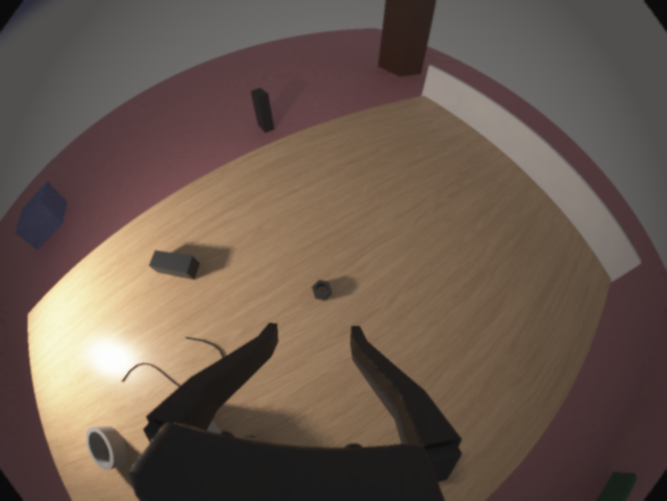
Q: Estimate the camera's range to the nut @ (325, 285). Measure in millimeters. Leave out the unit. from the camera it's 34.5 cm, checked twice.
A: 345
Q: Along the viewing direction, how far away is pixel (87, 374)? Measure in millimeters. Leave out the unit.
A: 252
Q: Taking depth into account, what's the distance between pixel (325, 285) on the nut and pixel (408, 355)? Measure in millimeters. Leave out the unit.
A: 152
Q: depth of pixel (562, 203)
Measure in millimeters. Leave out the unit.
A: 437
